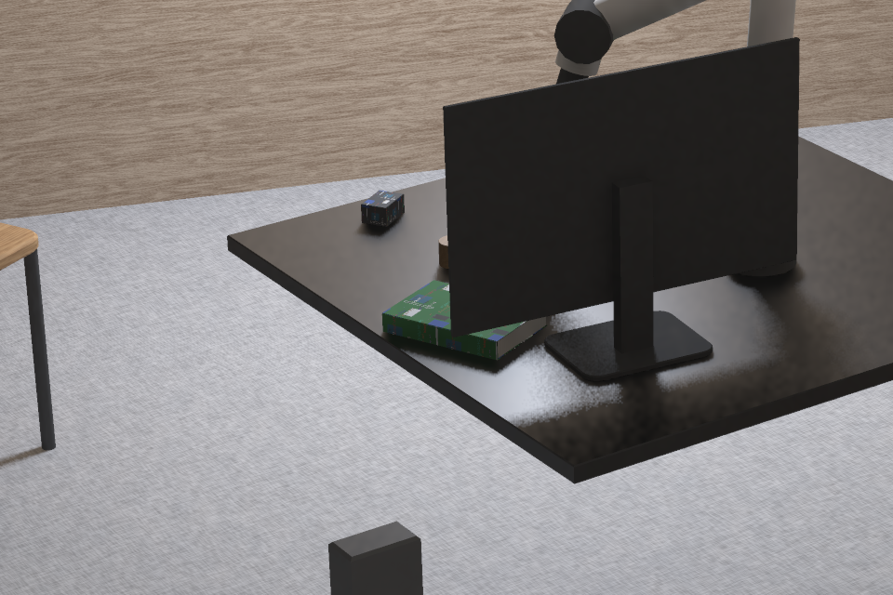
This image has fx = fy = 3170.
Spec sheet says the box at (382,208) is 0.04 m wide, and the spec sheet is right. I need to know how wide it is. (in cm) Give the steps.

True span ≈ 4.0 cm (given)
Answer: 4.0 cm
